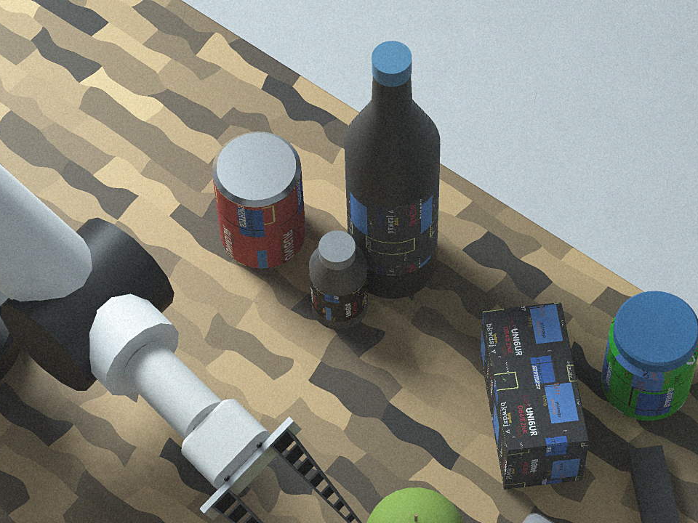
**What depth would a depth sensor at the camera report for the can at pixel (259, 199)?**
around 177 cm

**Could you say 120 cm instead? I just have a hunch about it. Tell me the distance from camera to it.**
around 177 cm

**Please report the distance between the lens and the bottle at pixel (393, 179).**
around 168 cm

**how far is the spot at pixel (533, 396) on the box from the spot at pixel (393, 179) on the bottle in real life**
around 21 cm

